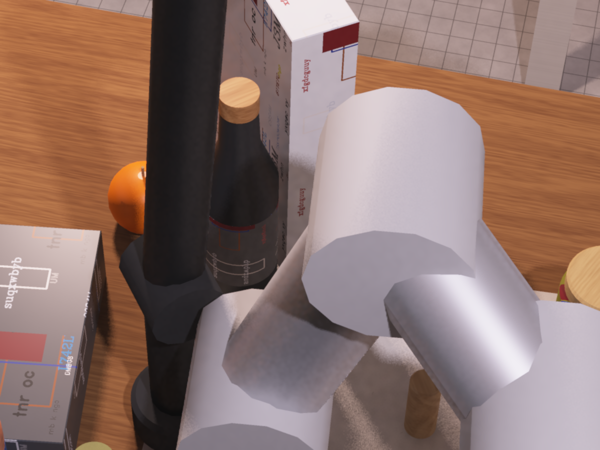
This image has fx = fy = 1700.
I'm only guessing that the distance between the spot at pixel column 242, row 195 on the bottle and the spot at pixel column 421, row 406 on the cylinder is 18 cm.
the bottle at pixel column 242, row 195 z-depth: 126 cm
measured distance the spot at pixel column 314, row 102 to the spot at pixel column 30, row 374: 29 cm
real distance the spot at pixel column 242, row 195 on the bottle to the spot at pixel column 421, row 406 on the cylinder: 21 cm
